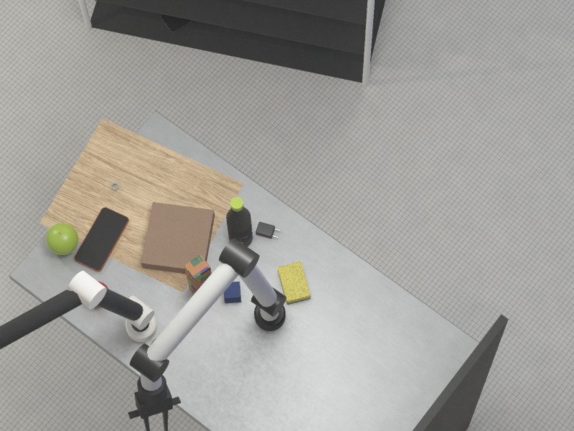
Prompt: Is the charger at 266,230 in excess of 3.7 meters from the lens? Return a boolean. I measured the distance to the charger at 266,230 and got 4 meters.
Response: True.

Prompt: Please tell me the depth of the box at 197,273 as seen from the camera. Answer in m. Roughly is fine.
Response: 3.8 meters.

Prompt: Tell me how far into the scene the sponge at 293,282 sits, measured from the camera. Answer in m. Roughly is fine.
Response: 3.9 meters from the camera.

